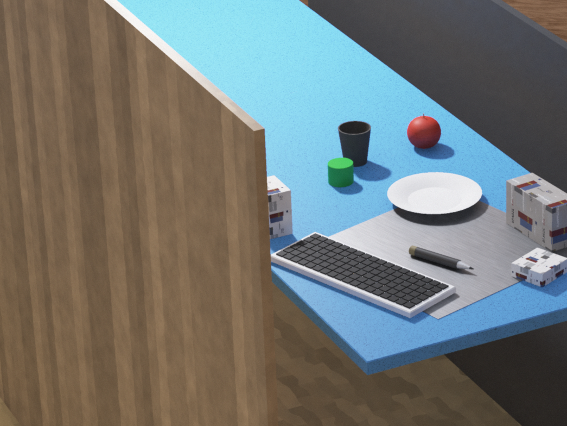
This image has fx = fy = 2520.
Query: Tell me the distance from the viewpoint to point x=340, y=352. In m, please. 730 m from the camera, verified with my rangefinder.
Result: 730 m can't be right. It looks like about 6.25 m.
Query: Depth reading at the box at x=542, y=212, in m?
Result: Roughly 4.82 m.
